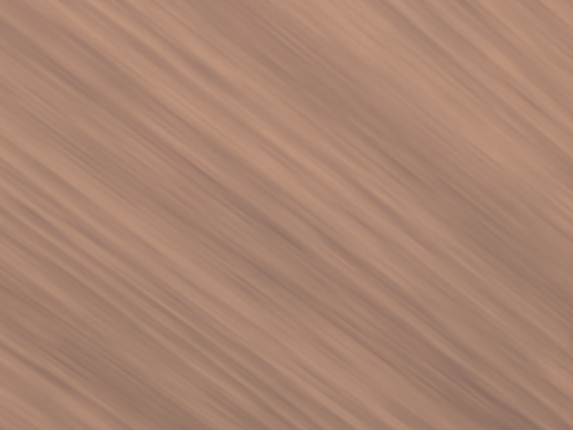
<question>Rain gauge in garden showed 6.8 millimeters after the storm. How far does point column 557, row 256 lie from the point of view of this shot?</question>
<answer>Depth: 213 millimeters.</answer>
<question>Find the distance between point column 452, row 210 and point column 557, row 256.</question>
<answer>Straight line: 41 millimeters.</answer>
